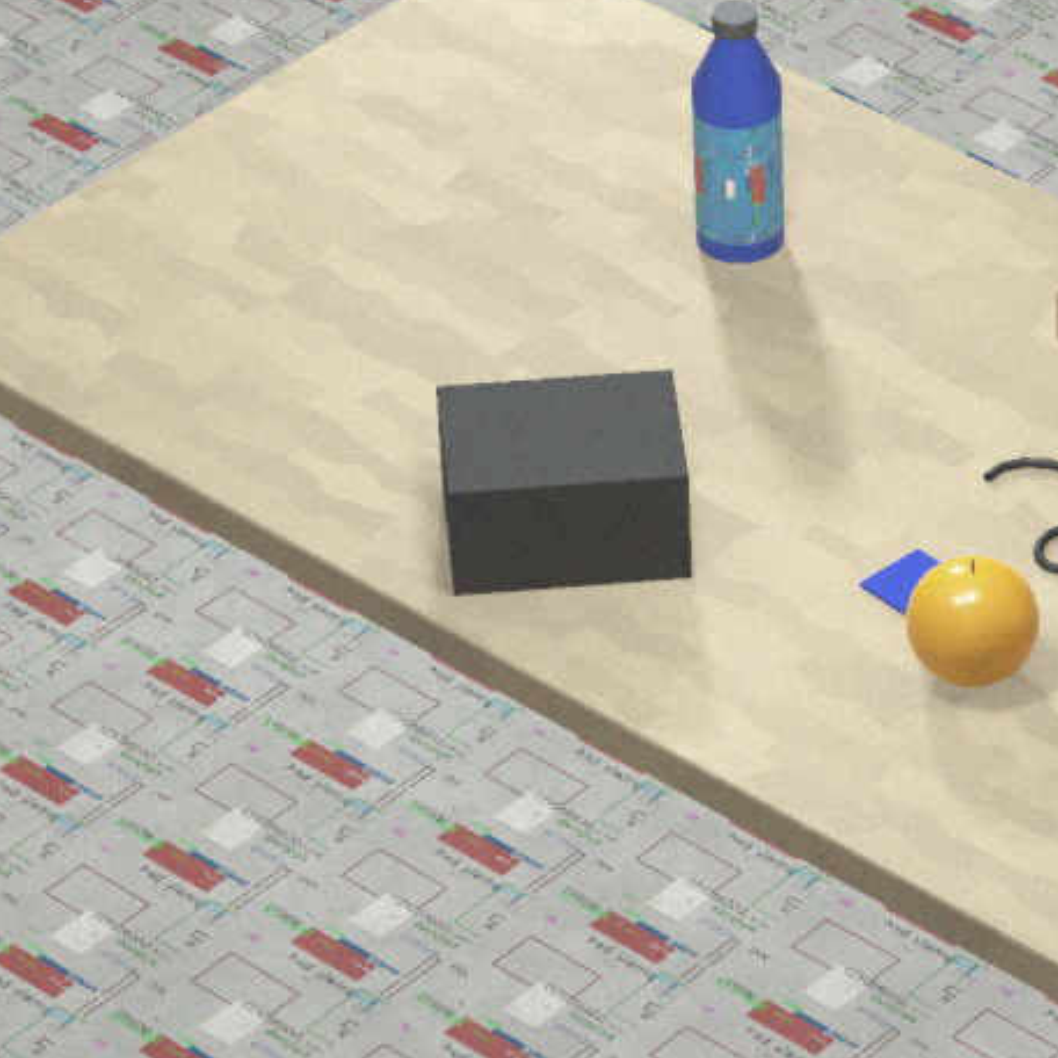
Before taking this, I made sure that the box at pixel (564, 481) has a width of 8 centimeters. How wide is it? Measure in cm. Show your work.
Physical span = 8.0 cm (from the question)
There's nothing to calculate: the width is 8.0 cm.
